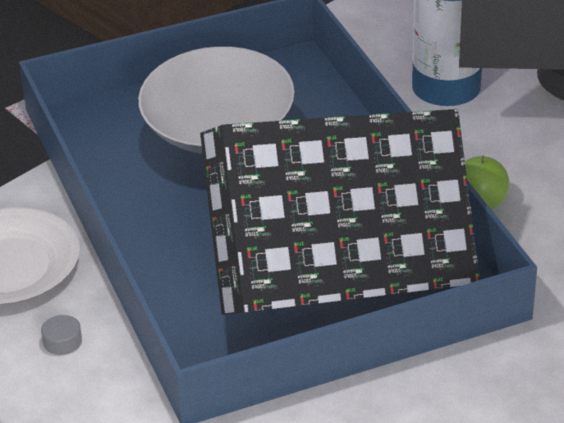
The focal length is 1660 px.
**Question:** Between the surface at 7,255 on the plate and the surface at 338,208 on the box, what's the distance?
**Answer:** 0.41 m

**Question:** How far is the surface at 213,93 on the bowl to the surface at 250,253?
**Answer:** 0.41 m

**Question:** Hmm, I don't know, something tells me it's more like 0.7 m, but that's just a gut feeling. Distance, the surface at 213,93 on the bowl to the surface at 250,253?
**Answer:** 0.41 m

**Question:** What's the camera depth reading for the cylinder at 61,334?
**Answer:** 1.76 m

